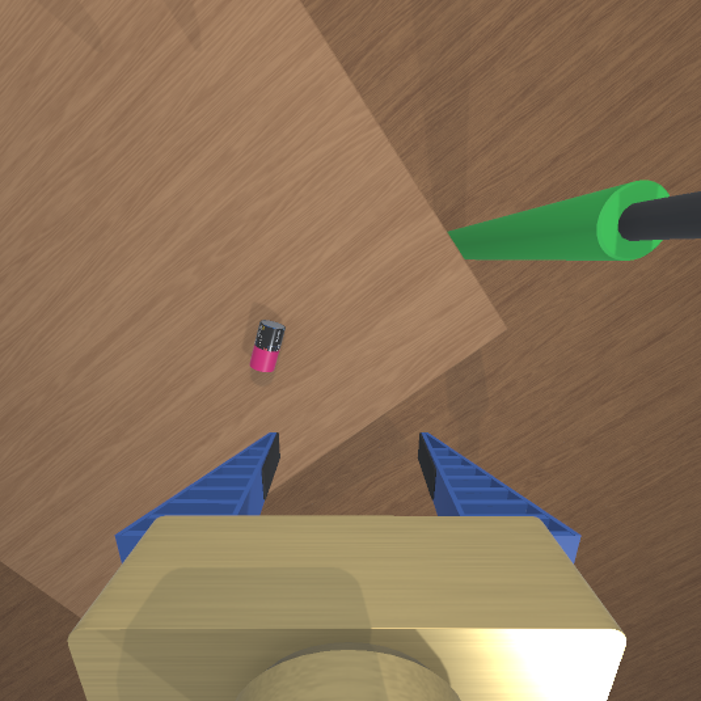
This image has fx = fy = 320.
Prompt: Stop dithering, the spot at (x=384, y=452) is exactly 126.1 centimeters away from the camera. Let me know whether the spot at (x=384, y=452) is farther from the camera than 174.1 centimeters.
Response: No.

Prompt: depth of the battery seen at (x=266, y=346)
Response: 40.3 centimeters.

